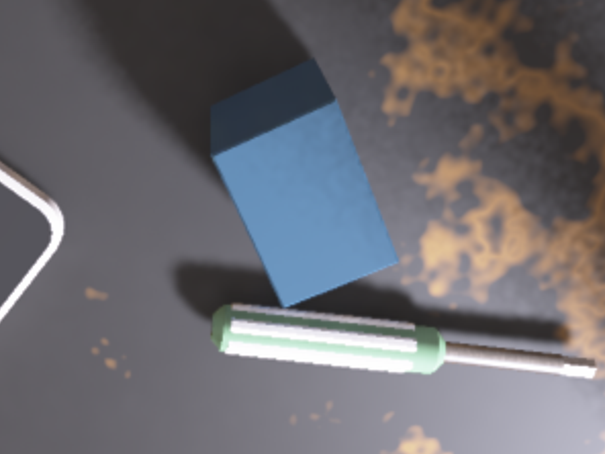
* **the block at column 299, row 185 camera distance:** 19.5 centimetres
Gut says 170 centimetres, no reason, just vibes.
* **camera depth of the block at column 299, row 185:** 19.5 centimetres
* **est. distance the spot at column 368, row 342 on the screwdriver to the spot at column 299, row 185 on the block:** 7 centimetres
